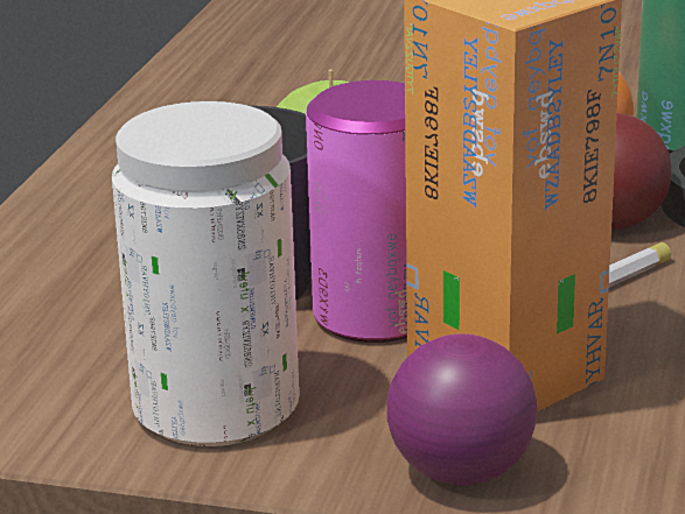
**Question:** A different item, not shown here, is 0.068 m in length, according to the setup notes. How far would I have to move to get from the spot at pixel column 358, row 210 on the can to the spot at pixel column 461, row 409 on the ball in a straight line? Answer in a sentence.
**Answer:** The spot at pixel column 358, row 210 on the can and the spot at pixel column 461, row 409 on the ball are 0.156 m apart.

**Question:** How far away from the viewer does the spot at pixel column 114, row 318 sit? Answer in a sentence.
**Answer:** Seen from the camera, the spot at pixel column 114, row 318 lies at a depth of 0.941 m.

